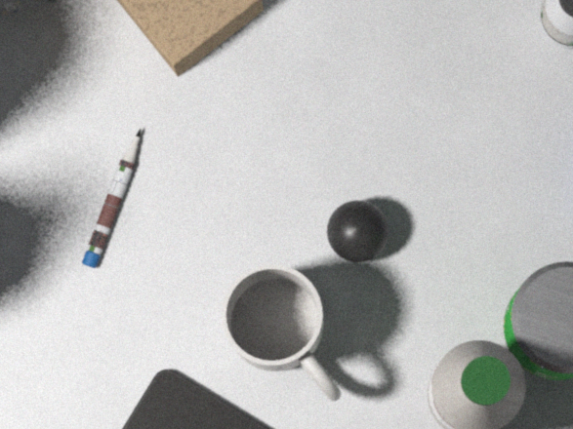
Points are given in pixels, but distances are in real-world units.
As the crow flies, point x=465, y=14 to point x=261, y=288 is 0.24 m.
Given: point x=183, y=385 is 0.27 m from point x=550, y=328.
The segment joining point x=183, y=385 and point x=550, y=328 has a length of 0.27 m.
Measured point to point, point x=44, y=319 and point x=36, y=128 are 0.13 m apart.
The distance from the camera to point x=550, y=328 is 1.99 m.
